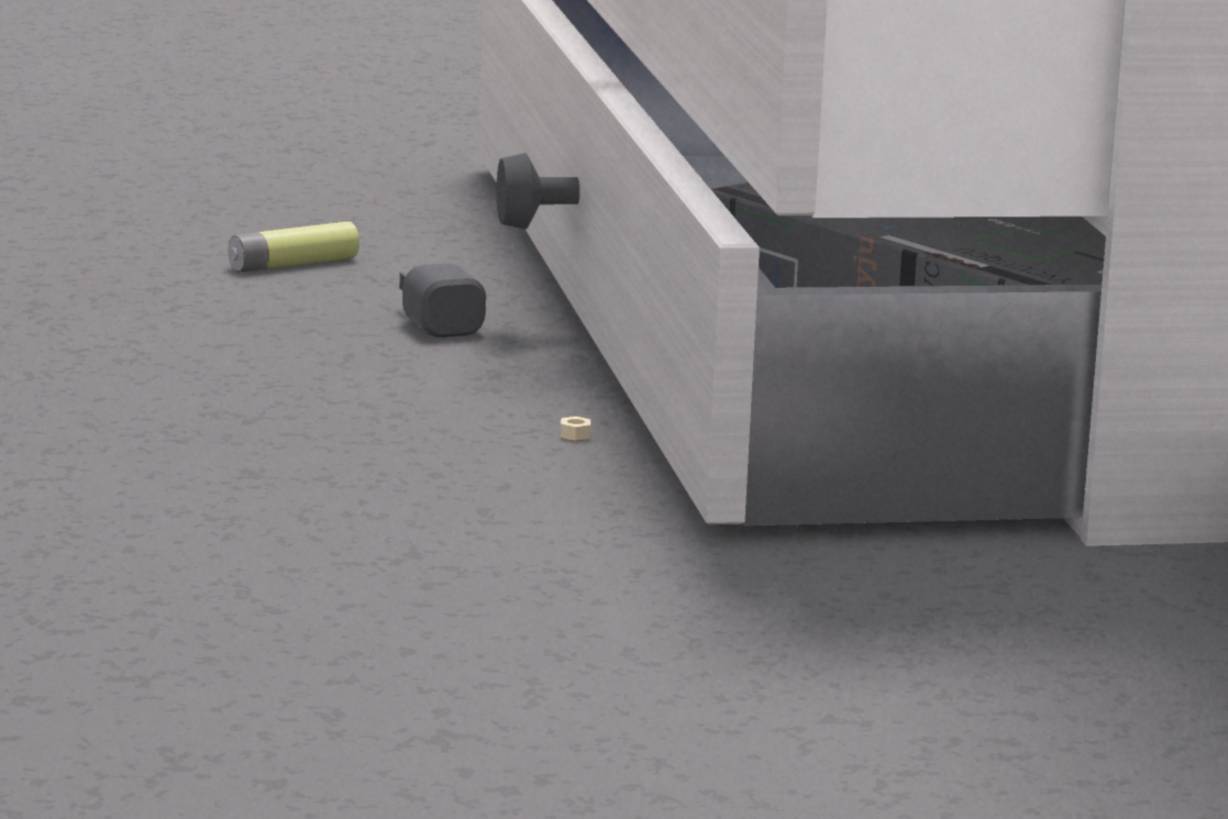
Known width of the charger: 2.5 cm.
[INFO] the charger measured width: 2.5 cm.
